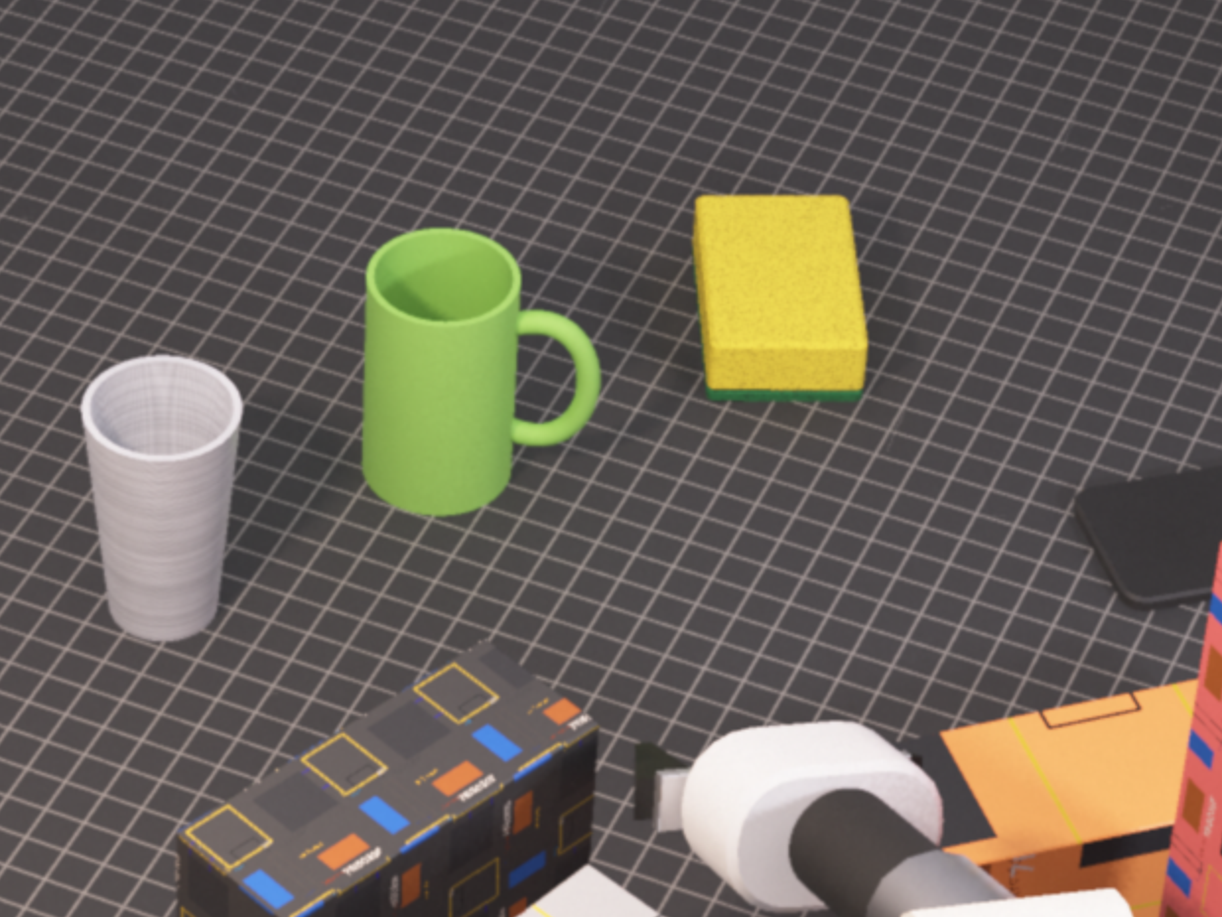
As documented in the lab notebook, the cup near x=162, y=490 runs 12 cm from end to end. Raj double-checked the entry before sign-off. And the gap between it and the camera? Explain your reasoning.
Actual size ≈ 12.0 cm, as given
Endpoints: (162, 357), (162, 639)
Size in the image = 639 − 357 = 282 px
Focal length ≈ 5300 px
Distance = focal length × actual size / size in the image = 5300 × 12.0 / 282 = 225.5 cm
